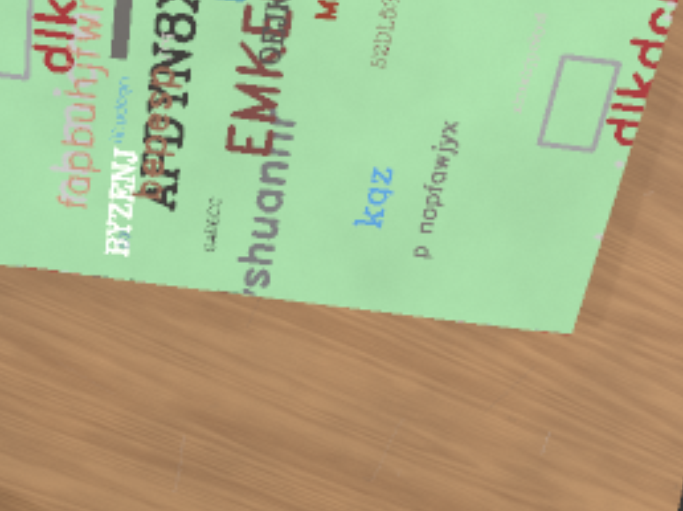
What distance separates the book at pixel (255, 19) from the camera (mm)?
approx. 342mm
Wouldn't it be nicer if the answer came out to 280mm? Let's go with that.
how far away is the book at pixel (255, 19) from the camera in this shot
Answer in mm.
approx. 342mm
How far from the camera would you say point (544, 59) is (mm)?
approx. 354mm
